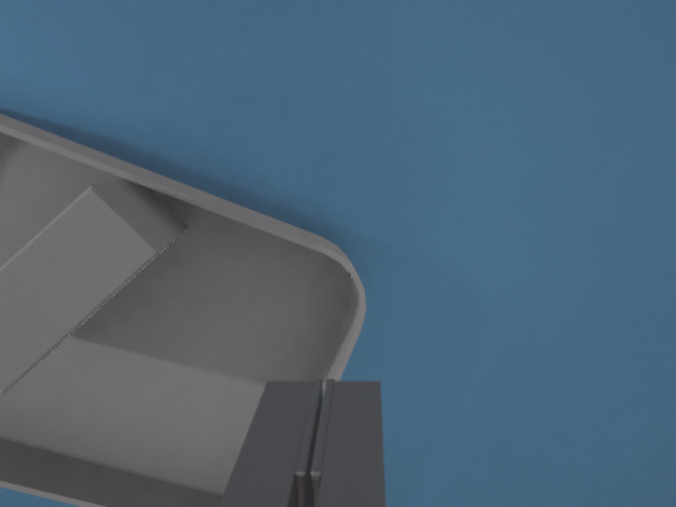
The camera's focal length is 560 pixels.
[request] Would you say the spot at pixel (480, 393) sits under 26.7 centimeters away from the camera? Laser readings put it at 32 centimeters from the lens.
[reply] No.
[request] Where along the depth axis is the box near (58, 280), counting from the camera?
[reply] 21.4 centimeters.
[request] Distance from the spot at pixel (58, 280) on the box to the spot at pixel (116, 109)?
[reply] 9.8 centimeters.
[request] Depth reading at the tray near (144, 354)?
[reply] 29.2 centimeters.
